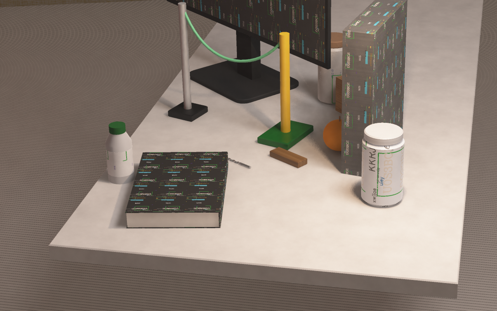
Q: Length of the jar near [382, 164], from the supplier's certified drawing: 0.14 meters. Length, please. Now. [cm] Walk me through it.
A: True span ≈ 14.0 cm, as given
There's nothing to calculate: the length is 14.0 cm.
